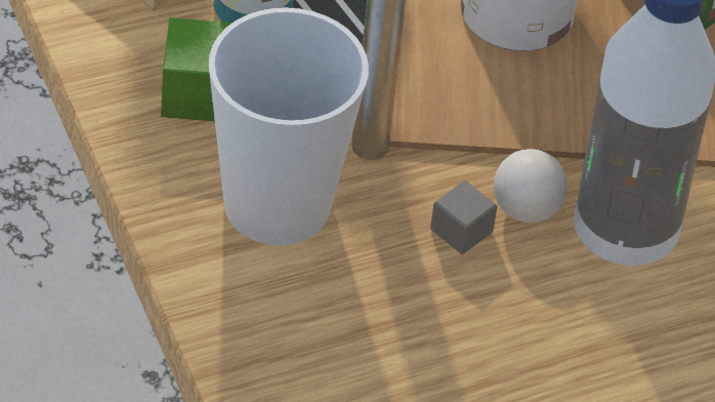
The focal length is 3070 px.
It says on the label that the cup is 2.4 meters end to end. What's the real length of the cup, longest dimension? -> It looks closer to 0.13 meters, so I'd double-check that 2.4 meters.
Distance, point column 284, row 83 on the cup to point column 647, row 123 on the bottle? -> Somewhere around 0.2 meters.
